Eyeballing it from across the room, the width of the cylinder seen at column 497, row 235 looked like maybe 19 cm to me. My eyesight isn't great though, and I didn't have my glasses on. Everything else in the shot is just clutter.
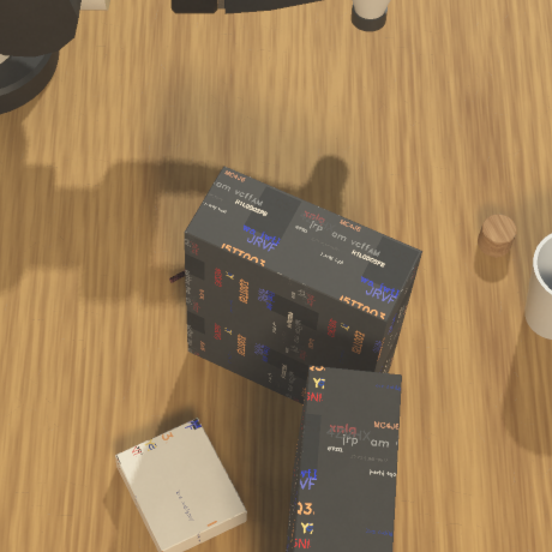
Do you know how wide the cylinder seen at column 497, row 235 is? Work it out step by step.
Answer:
Depth ≈ 117.0 cm
Opposite edges: (481, 230), (513, 241)
Apparent size = √((513 - 481)² + (241 - 230)²) = 34 px
Focal length ≈ 1390 px
Physical size = depth × apparent size / focal length = 117.0 × 34 / 1390 = 2.9 cm
